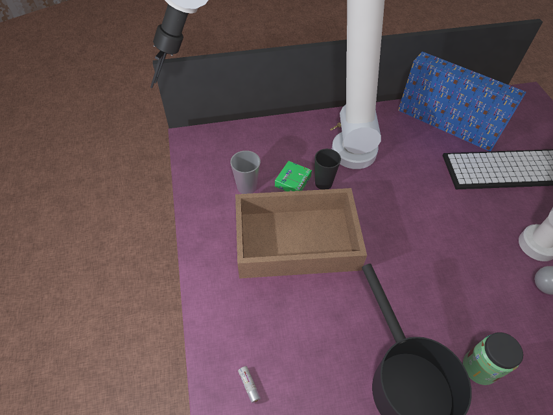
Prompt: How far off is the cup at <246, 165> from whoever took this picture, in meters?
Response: It's roughly 1.181 m from the lens.

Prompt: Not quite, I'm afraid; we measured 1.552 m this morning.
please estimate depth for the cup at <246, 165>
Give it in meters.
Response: 1.552 m.

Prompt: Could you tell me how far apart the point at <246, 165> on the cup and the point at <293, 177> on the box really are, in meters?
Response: Straight line: 0.178 m.

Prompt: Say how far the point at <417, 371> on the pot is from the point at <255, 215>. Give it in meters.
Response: It comes to 0.704 m.

